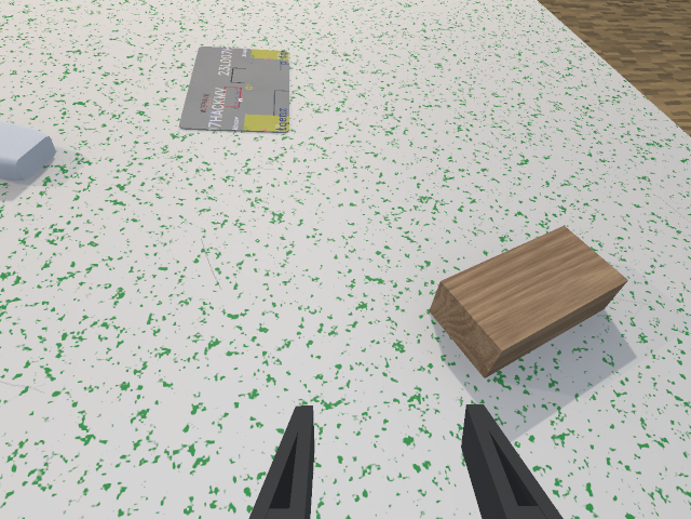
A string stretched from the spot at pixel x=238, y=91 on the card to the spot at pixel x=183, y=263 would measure 12.4 cm.
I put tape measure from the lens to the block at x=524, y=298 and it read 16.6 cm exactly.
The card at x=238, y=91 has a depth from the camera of 26.6 cm.
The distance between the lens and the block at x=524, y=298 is 16.6 cm.
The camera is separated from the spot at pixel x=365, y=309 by 17.9 cm.
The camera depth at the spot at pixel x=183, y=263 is 18.5 cm.
